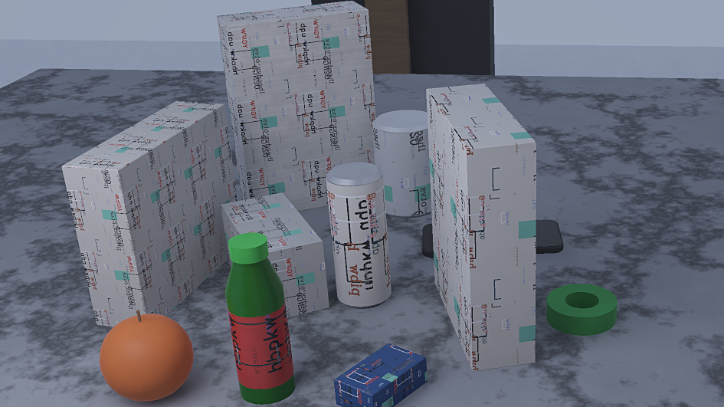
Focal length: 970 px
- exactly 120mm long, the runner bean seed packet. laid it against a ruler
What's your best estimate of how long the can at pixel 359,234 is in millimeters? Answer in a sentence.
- The overall length of the can at pixel 359,234 works out to 140mm.
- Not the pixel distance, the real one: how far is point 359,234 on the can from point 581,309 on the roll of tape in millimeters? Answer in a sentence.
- The Euclidean distance from point 359,234 on the can to point 581,309 on the roll of tape measures 216mm.
